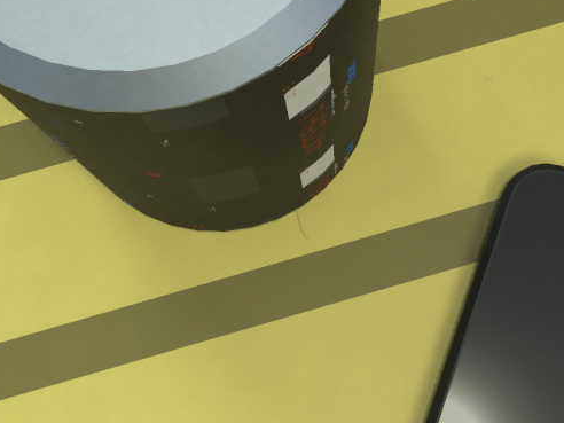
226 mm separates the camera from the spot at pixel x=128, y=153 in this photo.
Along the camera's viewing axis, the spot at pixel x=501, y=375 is 320 mm out.
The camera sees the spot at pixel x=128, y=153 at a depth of 226 mm.
